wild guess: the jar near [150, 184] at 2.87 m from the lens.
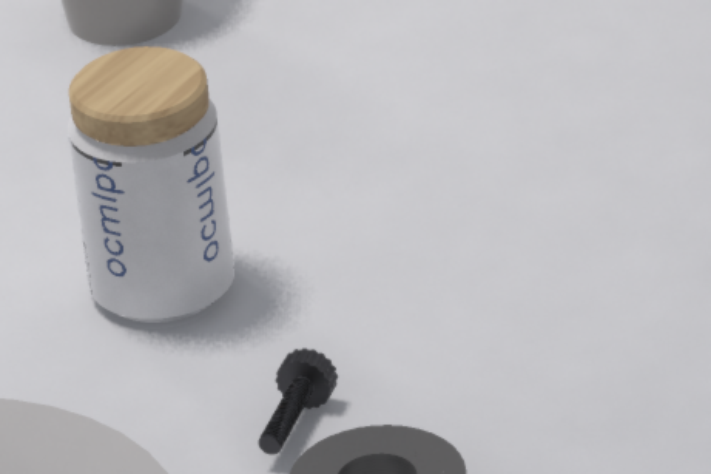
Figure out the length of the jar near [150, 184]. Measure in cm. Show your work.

Depth ≈ 212.0 cm
Edge pixels: (133, 47), (167, 320)
Apparent size = sqrt((167 - 133)^2 + (320 - 47)^2) = 275 px
Focal length ≈ 5050 px
True size = depth * apparent size / focal length = 212.0 * 275 / 5050 = 11.5 cm
